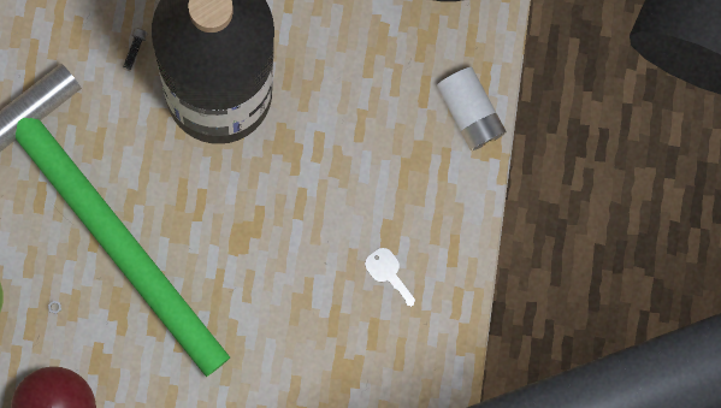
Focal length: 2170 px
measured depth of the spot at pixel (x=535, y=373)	2.7 metres
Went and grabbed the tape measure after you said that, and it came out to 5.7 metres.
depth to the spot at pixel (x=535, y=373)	5.7 metres
